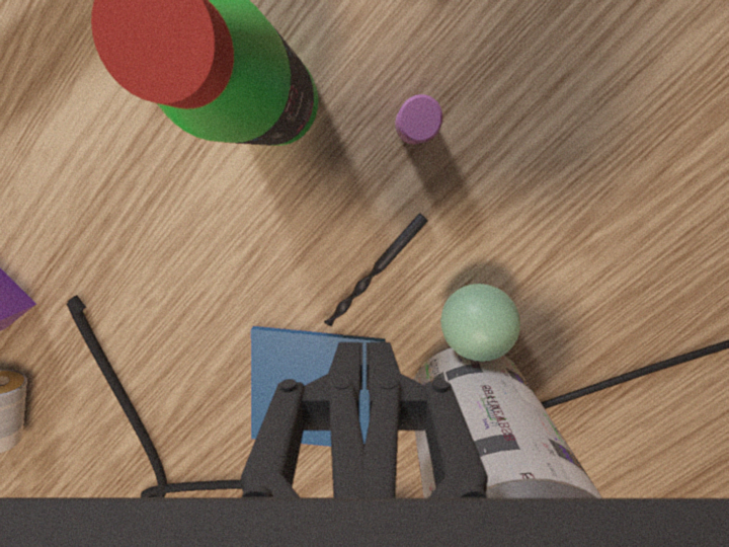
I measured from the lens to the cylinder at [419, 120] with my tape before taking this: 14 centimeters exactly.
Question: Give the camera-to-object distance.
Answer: 14 centimeters

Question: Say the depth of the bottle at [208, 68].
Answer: 7.6 centimeters

